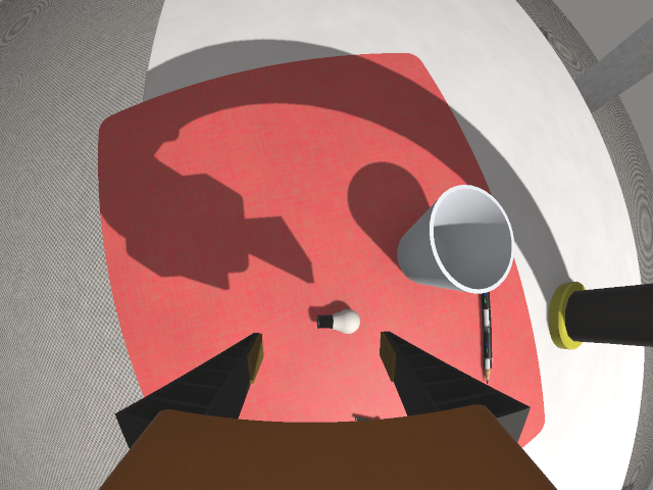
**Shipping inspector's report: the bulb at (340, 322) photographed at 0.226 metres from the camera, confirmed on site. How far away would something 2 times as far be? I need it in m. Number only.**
0.452

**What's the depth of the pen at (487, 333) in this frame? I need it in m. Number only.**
0.255

